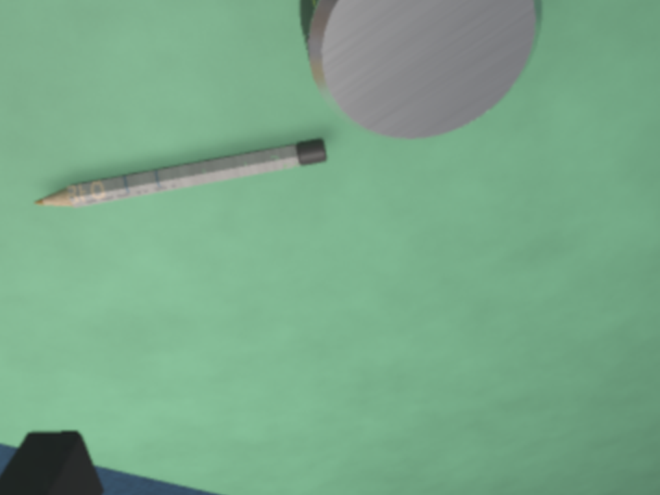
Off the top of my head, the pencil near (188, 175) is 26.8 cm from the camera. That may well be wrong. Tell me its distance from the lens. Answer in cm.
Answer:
29.5 cm
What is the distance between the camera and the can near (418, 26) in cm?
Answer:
23 cm
